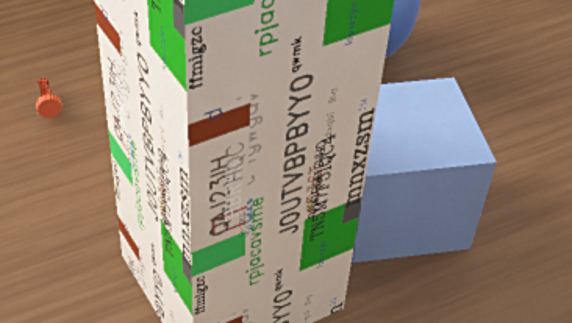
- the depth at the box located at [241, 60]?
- roughly 10.4 inches
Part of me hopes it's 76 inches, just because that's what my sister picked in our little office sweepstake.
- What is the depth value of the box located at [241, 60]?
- roughly 10.4 inches
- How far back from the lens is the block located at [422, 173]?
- roughly 14.7 inches
